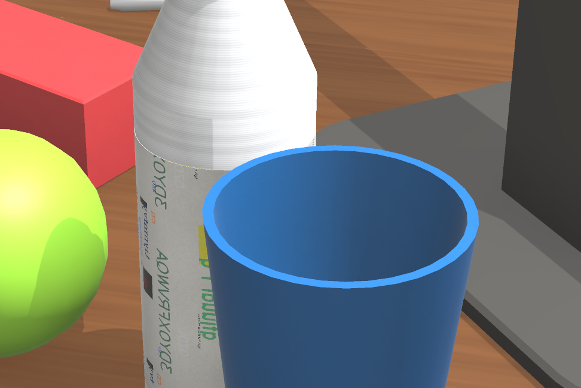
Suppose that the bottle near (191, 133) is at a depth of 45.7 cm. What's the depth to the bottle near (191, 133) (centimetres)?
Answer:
45.7 cm, going by the figure you gave.
